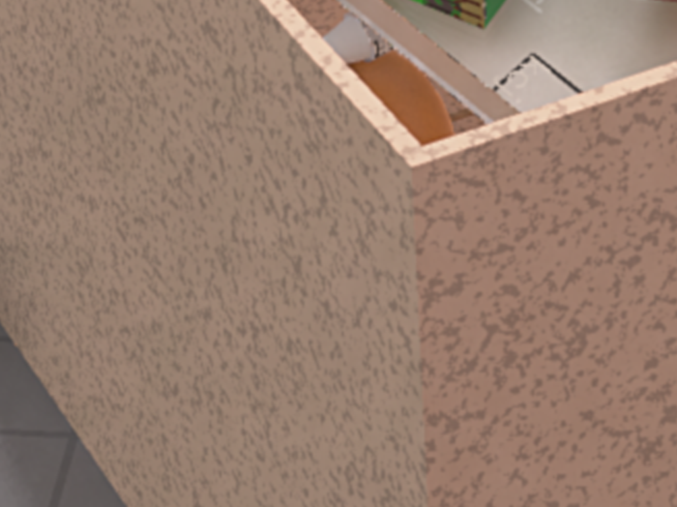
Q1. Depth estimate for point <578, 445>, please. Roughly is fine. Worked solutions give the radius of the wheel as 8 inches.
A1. 24 inches.

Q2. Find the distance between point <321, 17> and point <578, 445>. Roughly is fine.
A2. 15 inches.

